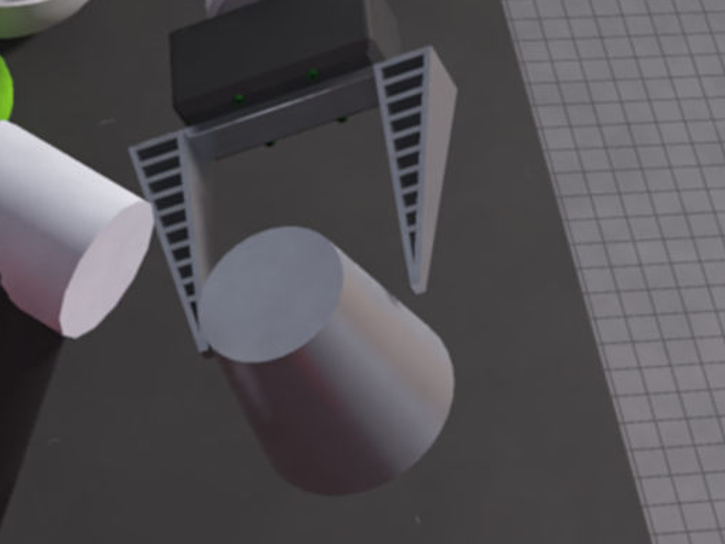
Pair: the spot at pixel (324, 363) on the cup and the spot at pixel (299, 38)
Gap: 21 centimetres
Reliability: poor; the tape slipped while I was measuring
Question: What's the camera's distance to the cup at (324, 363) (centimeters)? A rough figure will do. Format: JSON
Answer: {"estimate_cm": 93}

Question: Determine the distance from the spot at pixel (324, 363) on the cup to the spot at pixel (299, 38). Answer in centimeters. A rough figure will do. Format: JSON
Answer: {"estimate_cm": 17}

